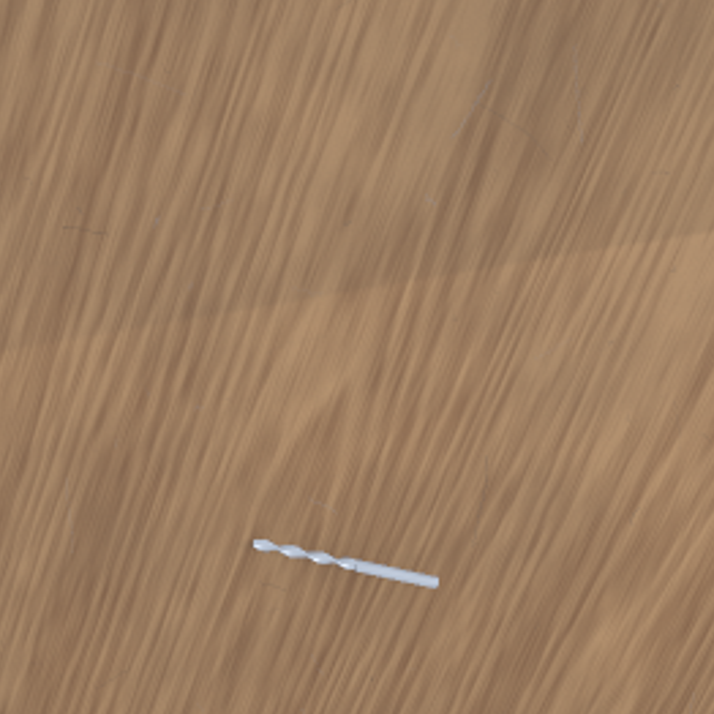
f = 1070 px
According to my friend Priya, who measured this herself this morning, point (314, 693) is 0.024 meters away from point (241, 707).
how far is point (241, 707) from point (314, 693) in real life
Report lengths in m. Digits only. 0.024
